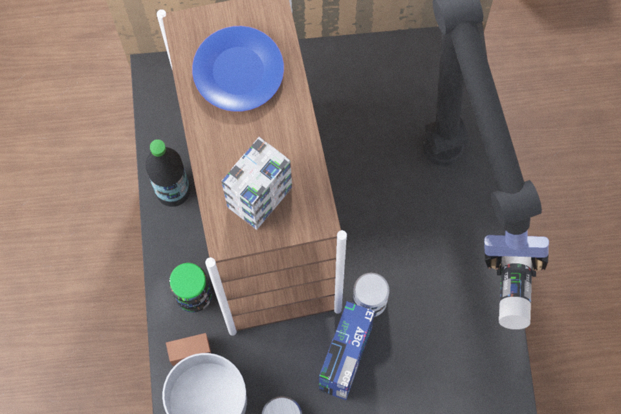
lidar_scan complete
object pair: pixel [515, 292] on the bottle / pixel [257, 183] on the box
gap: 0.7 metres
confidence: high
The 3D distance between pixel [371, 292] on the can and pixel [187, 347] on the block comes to 0.4 metres.
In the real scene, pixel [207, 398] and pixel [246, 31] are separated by 0.9 metres, point to point.
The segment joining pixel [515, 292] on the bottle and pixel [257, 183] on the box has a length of 0.7 metres.
